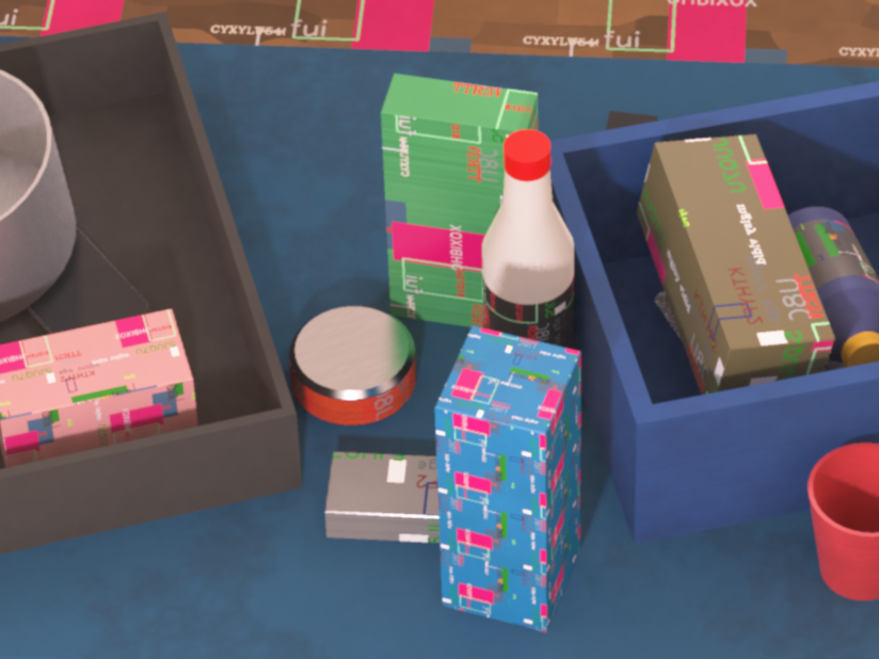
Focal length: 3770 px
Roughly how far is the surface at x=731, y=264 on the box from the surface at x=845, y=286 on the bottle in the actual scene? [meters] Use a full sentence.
From the surface at x=731, y=264 on the box to the surface at x=845, y=286 on the bottle it is 0.08 m.
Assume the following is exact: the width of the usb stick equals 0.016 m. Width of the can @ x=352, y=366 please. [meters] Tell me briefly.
Edge to edge, the can @ x=352, y=366 spans 0.08 m.
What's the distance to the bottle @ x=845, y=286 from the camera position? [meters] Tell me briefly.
The bottle @ x=845, y=286 is at a depth of 2.48 m.
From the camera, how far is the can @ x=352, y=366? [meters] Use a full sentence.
The camera sees the can @ x=352, y=366 at a depth of 2.53 m.
